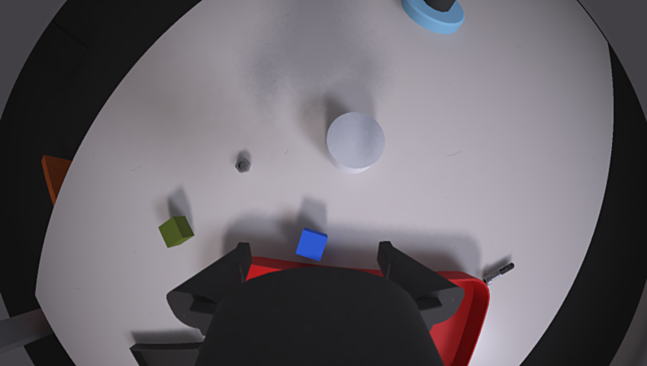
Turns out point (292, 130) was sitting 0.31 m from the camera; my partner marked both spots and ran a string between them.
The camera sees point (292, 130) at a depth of 0.31 m.
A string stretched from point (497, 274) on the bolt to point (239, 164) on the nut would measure 0.42 m.
